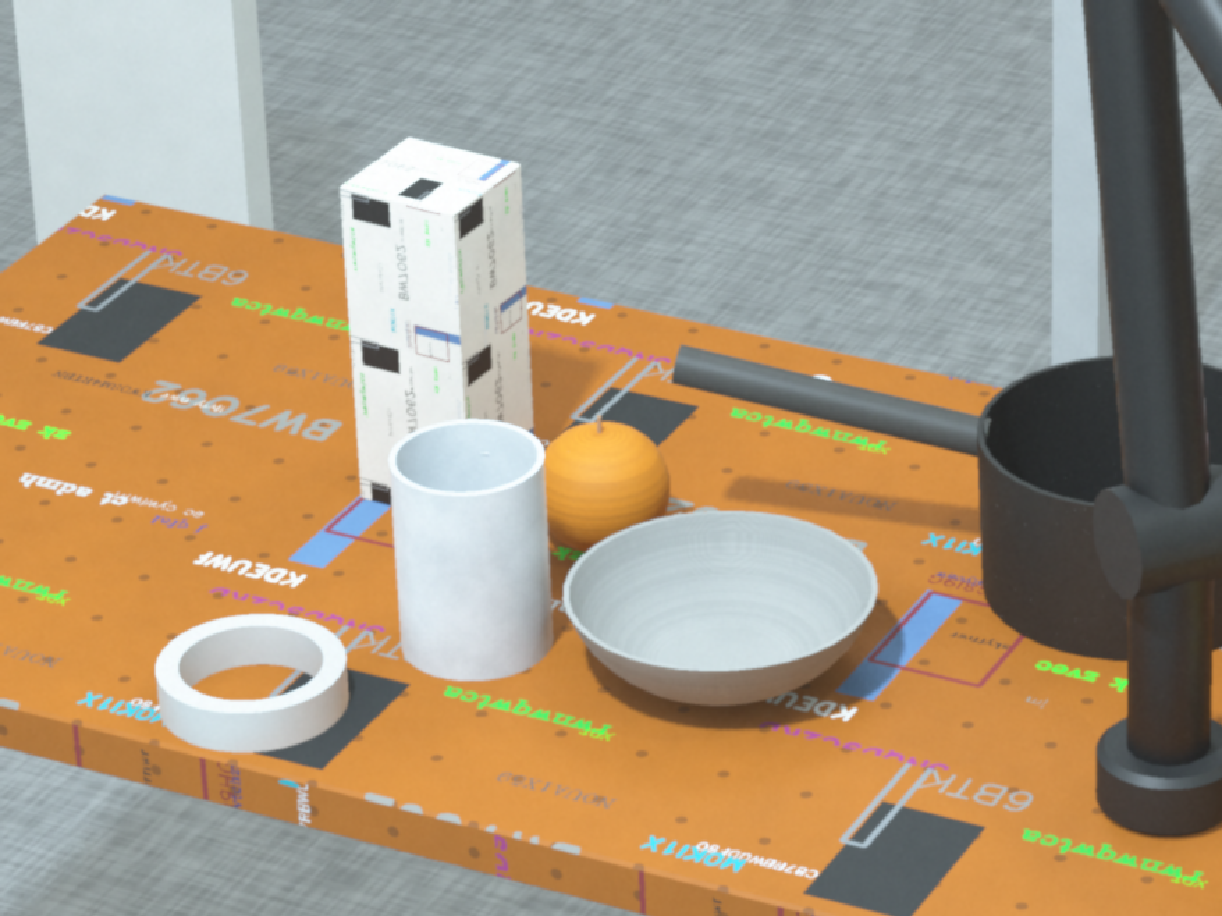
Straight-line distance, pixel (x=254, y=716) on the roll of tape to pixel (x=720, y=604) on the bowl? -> 27 cm.
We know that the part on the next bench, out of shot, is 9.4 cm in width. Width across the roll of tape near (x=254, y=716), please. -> 10 cm.
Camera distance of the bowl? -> 293 cm.
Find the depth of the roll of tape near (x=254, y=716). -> 281 cm.
